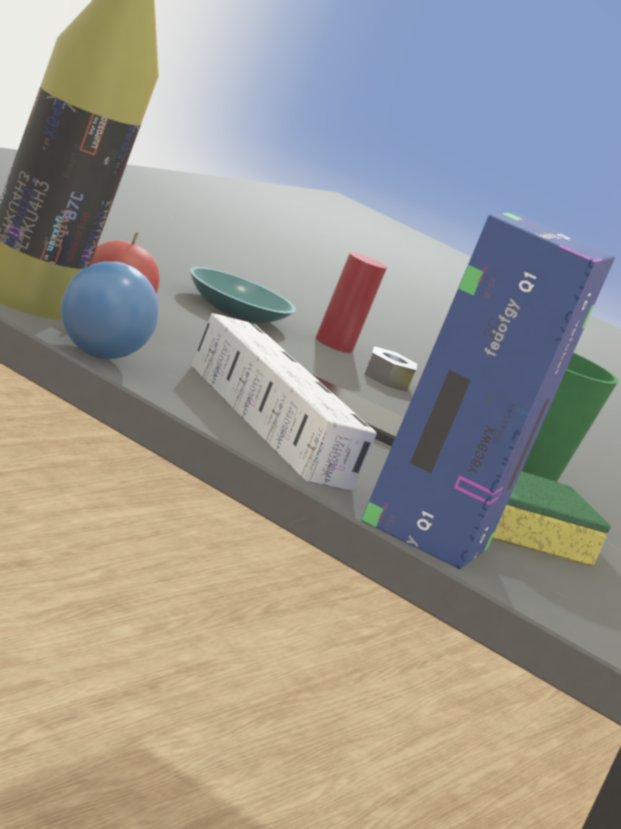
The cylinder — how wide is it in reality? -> About 0.03m
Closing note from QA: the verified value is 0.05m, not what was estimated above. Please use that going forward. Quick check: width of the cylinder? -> 0.05m
